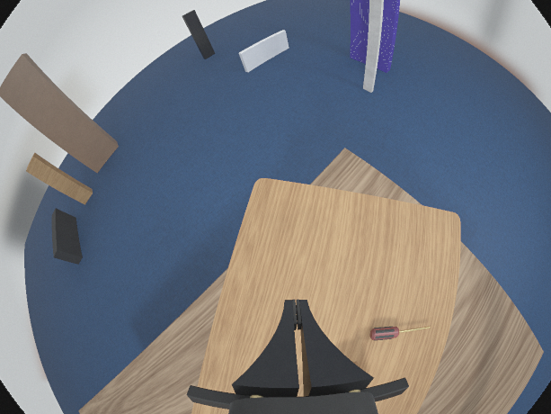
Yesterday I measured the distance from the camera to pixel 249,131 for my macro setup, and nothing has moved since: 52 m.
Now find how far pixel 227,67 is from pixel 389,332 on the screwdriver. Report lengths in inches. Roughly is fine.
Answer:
94 in
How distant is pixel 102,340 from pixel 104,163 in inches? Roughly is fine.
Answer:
72 in
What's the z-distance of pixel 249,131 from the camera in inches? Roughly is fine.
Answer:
I think there's been a mix-up: it looks like 52 in, not 52 m.
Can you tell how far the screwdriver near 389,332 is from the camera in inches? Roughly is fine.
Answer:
9 in
